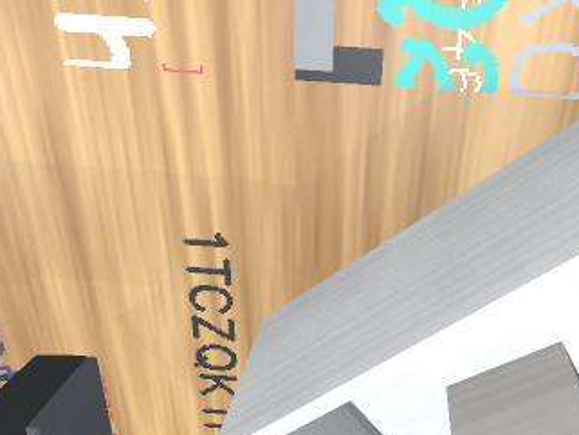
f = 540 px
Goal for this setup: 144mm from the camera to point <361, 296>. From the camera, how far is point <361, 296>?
about 121mm

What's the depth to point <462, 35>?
about 112mm

